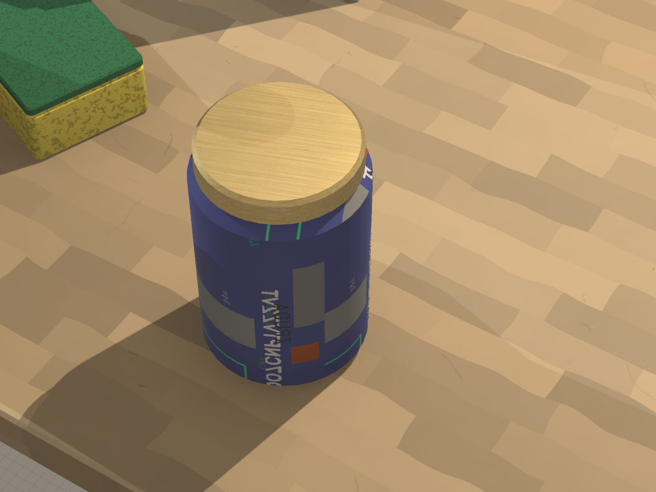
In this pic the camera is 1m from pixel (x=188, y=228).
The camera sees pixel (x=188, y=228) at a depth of 1m.
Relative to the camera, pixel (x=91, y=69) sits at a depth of 1.02m.
